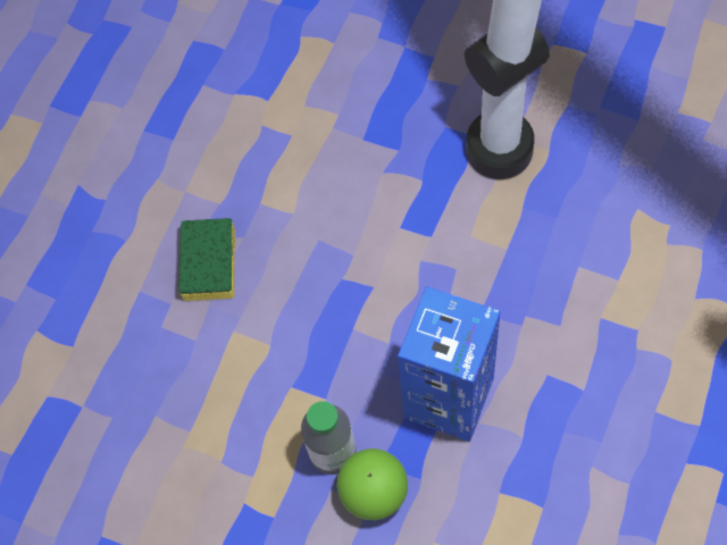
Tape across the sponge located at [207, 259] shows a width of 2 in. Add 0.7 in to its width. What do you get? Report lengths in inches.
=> Going by the figure you gave, it's 2.7 in.
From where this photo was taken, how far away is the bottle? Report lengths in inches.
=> Depth: 39.9 in.
